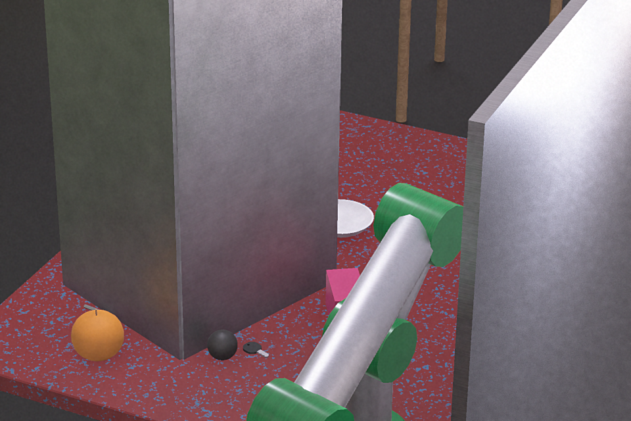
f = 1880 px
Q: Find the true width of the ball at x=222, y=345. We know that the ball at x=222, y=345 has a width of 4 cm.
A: 4 cm
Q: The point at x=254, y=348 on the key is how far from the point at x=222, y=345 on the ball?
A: roughly 6 cm
